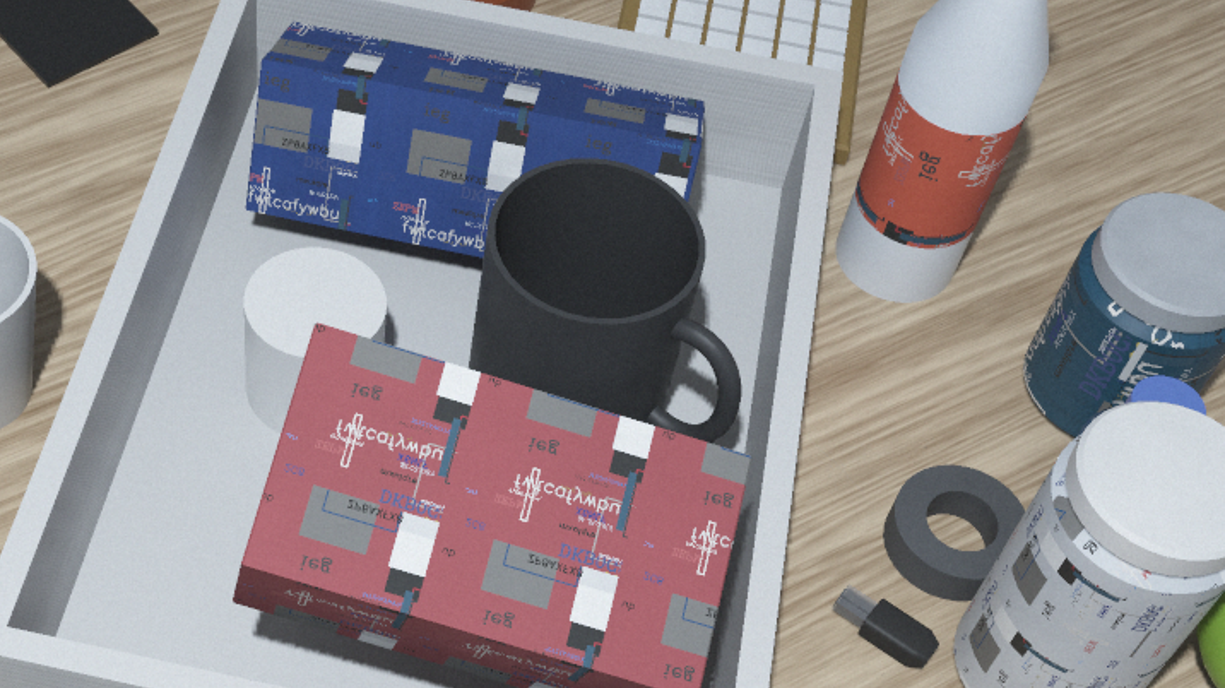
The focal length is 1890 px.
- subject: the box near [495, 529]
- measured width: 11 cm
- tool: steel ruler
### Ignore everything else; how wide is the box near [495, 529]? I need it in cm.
From what you told me, 11 cm.

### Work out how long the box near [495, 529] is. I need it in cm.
It's 17.3 cm long.

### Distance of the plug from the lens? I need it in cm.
It's 82.6 cm away.

